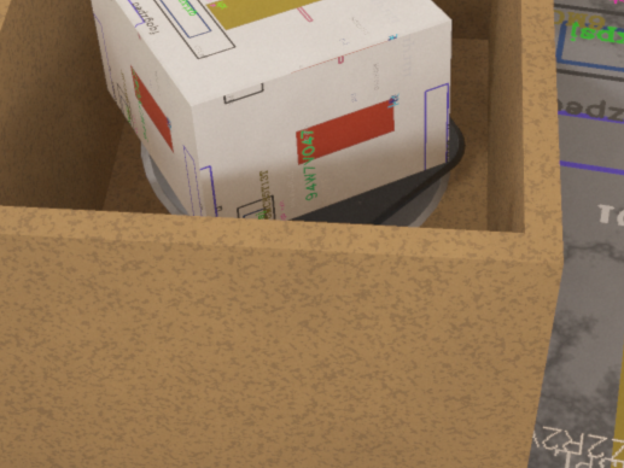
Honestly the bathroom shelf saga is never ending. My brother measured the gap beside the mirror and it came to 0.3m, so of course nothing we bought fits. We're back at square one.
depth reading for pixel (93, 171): 0.626m
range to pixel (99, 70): 0.628m
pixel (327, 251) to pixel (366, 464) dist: 0.118m
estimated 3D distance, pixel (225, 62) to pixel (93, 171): 0.199m
